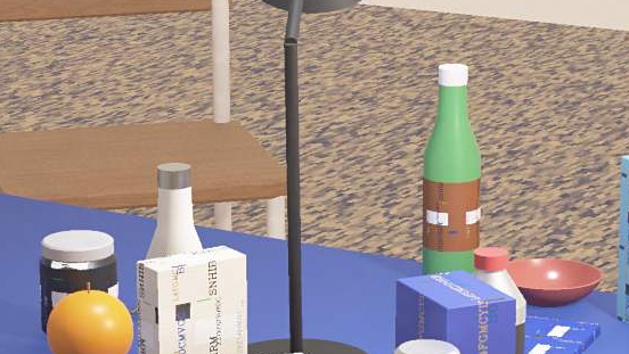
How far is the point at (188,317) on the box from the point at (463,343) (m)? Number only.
0.26
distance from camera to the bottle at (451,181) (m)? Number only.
2.67
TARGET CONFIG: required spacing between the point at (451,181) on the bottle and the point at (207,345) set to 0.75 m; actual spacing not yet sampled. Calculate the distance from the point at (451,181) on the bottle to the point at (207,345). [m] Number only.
0.51
